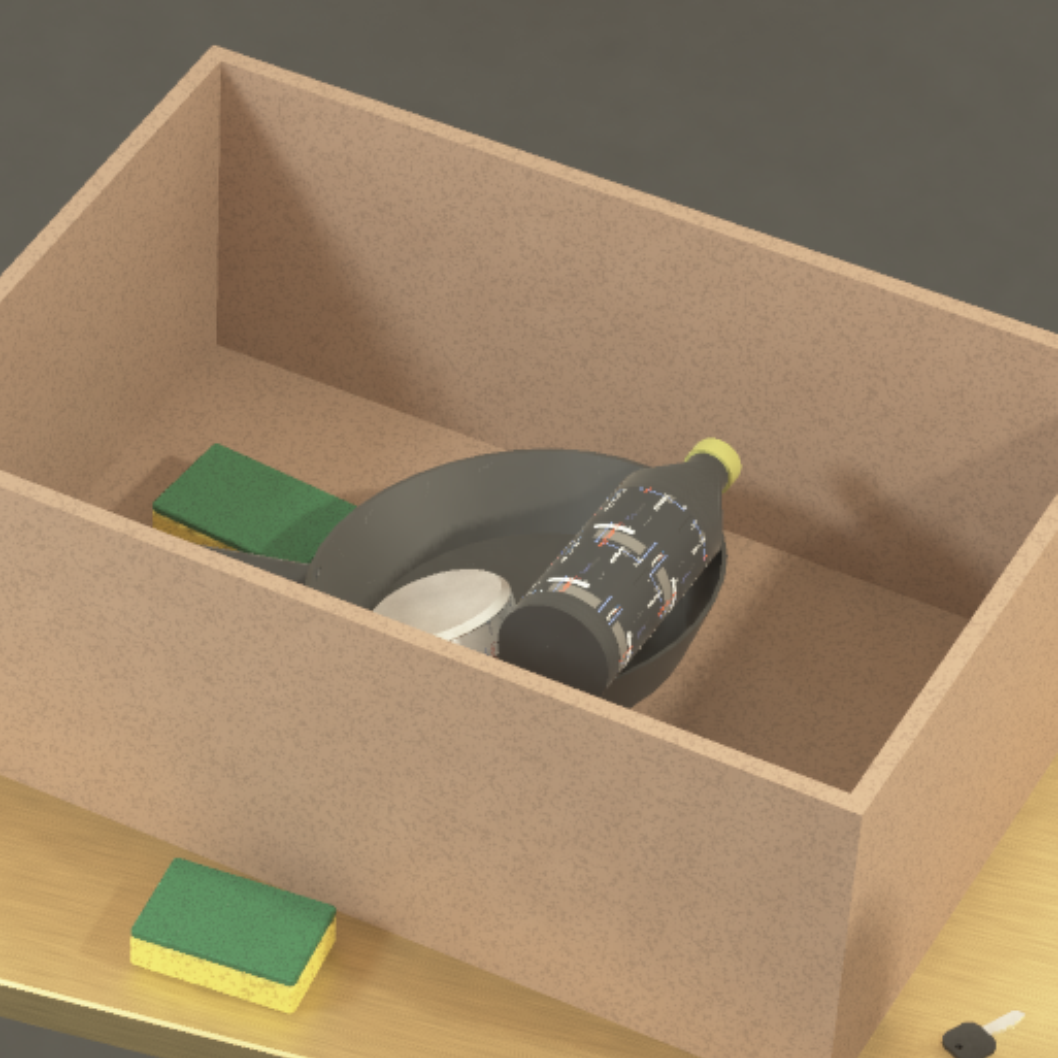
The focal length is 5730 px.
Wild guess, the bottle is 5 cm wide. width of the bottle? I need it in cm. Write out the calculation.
Distance ≈ 314.5 cm
Opposite edges: (584, 527), (676, 603)
Size in the image = √((676 - 584)² + (603 - 527)²) = 119 px
Actual size = distance · size in the image / focal length = 314.5 · 119 / 5730 = 6.5 cm
